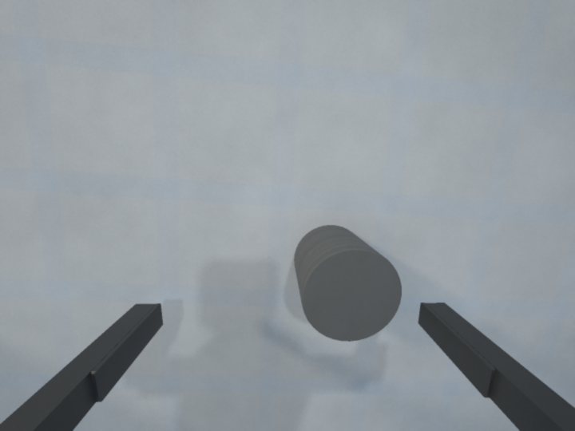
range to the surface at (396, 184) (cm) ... 12.3
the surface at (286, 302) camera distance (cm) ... 13.2
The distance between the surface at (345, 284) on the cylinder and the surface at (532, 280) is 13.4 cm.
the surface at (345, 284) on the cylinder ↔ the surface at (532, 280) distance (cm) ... 13.4
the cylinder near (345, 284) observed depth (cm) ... 8.5
